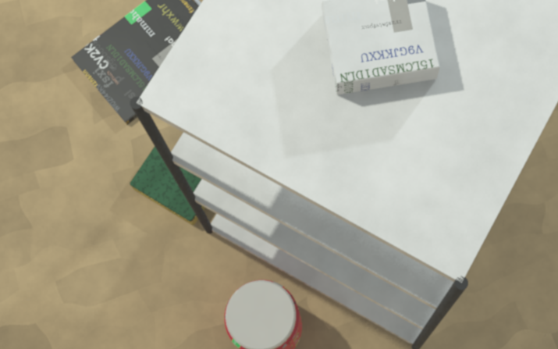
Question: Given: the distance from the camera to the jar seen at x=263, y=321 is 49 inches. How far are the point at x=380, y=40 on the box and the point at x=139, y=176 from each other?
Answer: Roughly 23.6 inches

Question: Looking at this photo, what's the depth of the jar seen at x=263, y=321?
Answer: 49 inches

